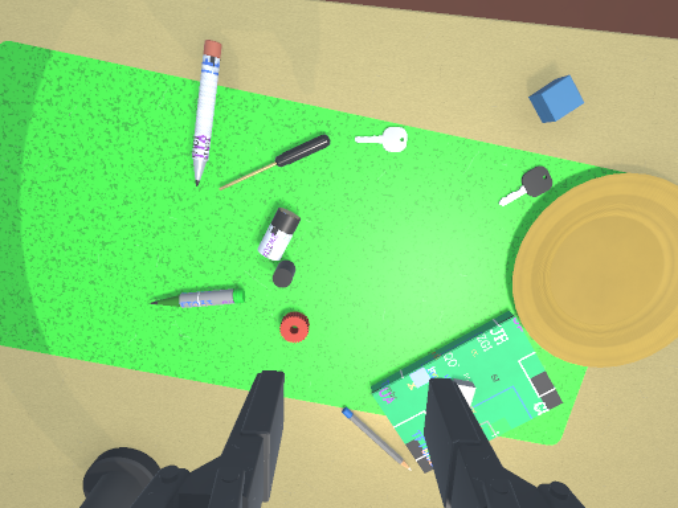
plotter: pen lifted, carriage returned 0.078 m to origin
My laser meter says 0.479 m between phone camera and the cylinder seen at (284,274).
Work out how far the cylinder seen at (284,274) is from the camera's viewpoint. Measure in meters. 0.479
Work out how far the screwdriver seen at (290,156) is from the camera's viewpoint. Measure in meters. 0.474
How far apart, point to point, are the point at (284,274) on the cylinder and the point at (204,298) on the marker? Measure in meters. 0.103
